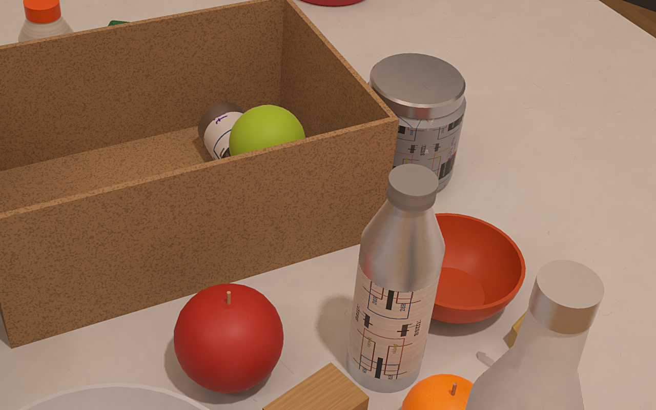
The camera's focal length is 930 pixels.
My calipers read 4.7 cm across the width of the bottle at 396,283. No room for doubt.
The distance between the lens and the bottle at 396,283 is 52.1 cm.
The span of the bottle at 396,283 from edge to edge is 4.7 cm.
